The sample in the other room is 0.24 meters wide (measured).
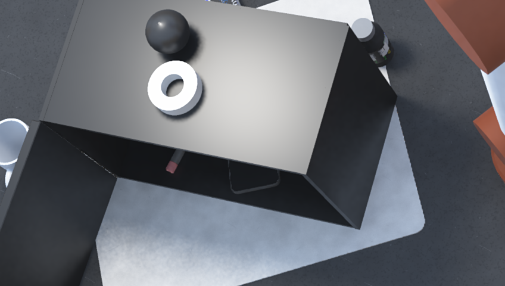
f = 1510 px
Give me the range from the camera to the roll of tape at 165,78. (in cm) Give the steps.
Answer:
True size ~ 7.0 cm
Edges: (156, 69), (193, 106)
Apparent size = sqrt((193 - 156)**2 + (106 - 69)**2) = 52 px
Depth = focal length * true size / apparent size = 1510 * 7.0 / 52 = 203.3 cm
